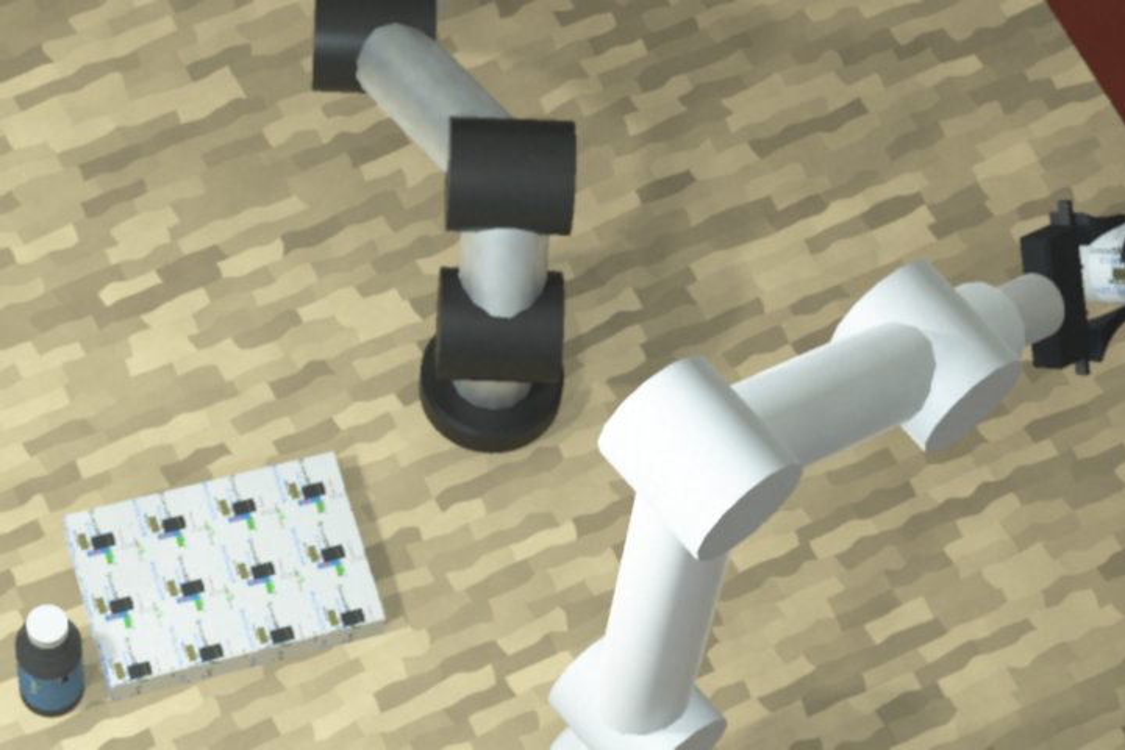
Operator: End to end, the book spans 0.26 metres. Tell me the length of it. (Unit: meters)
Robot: It's 0.26 metres long.
